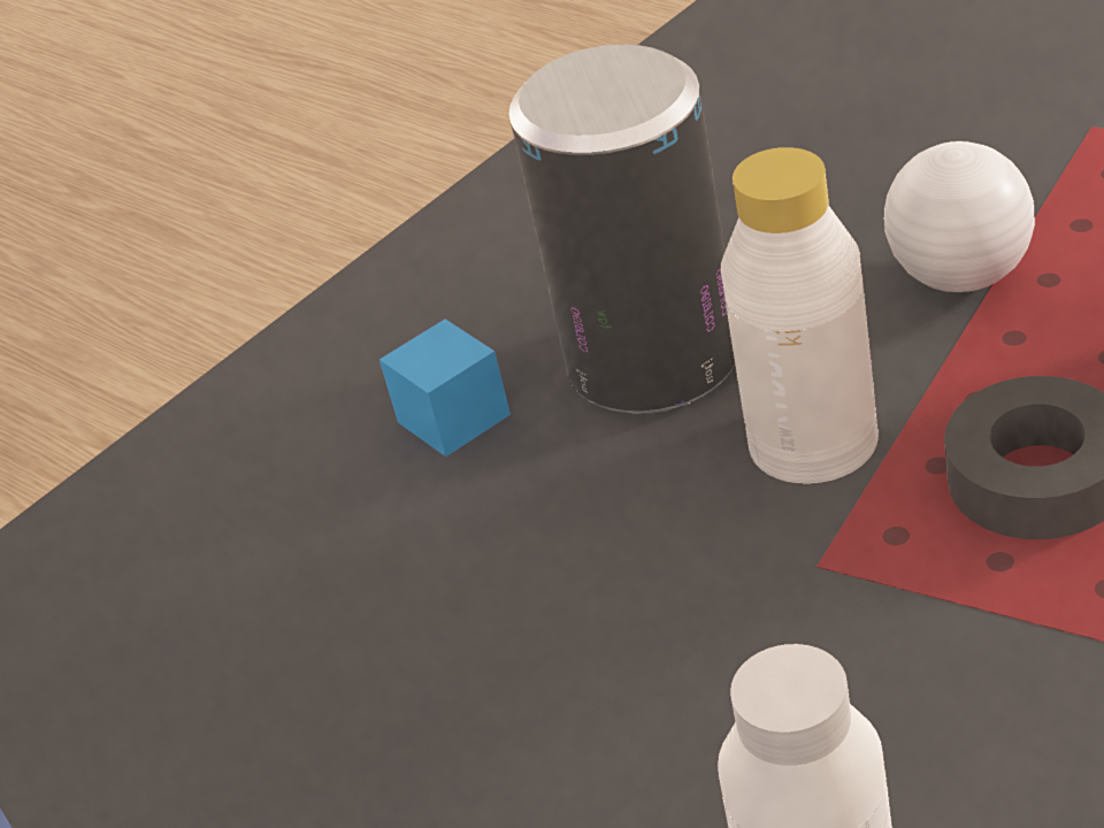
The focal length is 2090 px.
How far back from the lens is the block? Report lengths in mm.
It's about 750 millimetres away.
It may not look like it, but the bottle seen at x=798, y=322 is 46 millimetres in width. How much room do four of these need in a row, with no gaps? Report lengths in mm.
That would be 184 millimetres.
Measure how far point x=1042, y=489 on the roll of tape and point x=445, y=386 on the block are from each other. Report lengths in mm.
I get 220 millimetres.
